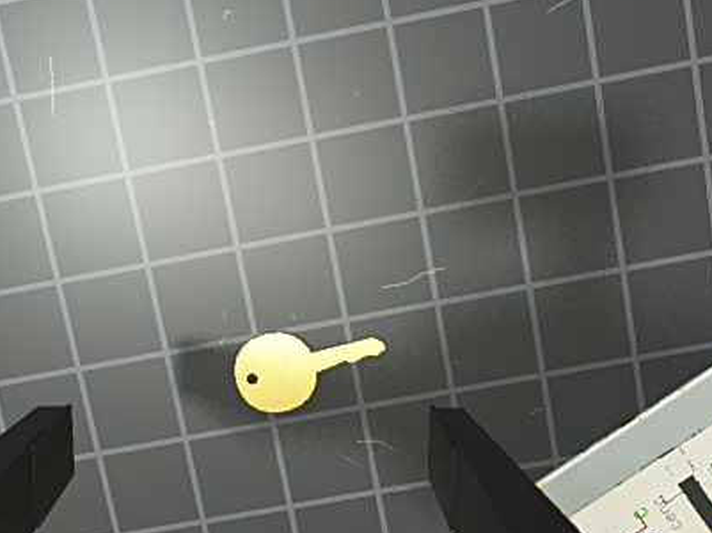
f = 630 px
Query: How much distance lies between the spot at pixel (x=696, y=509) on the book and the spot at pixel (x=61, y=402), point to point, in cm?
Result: 20.7 centimeters
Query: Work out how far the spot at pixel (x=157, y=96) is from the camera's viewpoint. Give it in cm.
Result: 19.8 centimeters
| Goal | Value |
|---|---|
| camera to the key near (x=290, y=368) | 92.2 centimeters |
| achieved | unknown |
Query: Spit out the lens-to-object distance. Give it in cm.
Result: 21.4 centimeters
